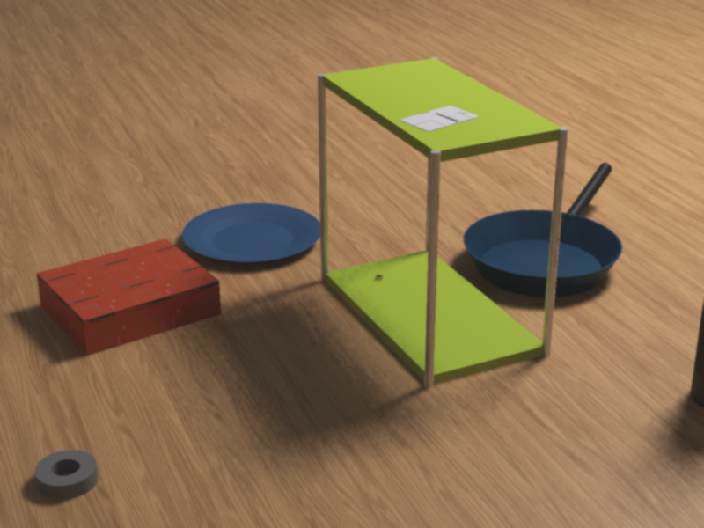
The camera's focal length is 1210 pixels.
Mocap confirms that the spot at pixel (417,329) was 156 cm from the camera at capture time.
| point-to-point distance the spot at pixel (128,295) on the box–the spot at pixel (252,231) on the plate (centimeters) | 33 |
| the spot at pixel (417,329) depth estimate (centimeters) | 156 |
